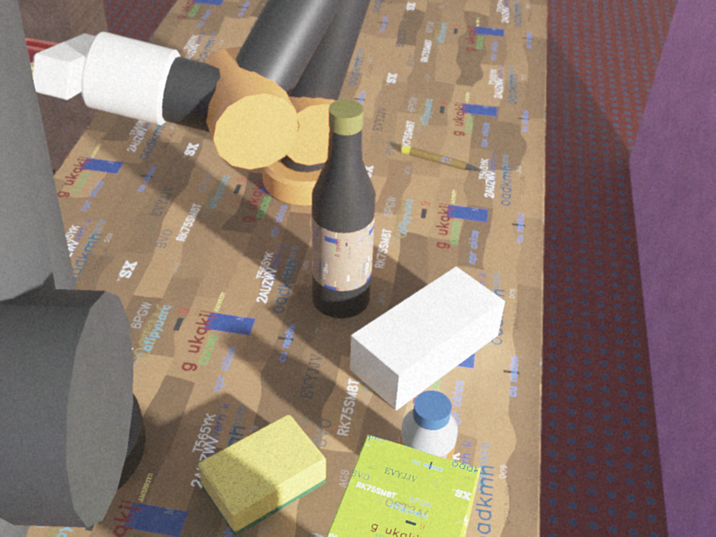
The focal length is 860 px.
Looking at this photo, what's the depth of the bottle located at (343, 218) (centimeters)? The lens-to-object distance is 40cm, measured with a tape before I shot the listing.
40
